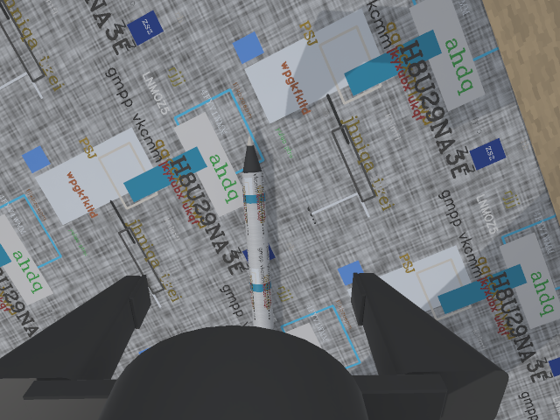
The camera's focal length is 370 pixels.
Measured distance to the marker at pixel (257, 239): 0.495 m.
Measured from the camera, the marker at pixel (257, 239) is 0.495 m away.
